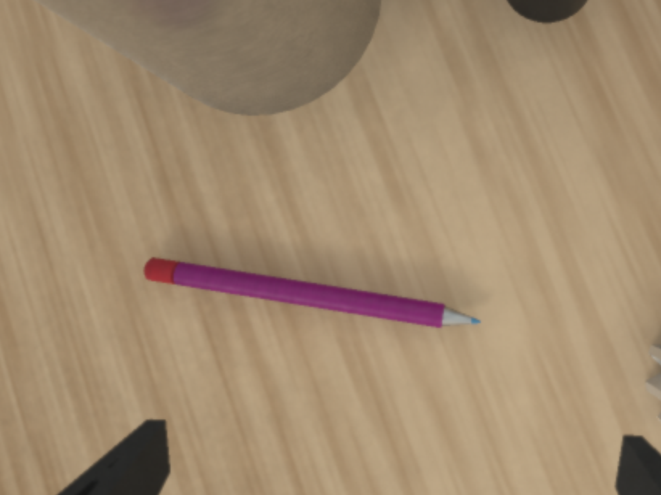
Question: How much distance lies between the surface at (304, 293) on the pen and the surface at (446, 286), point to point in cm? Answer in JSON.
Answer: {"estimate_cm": 4.3}

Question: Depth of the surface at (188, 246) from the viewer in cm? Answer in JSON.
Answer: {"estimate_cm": 18.6}

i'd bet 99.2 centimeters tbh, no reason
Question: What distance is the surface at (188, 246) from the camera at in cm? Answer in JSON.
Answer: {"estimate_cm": 18.6}

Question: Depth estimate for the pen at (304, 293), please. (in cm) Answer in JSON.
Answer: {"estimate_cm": 16.9}

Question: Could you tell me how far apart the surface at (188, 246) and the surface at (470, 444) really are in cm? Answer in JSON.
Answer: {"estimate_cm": 10.8}

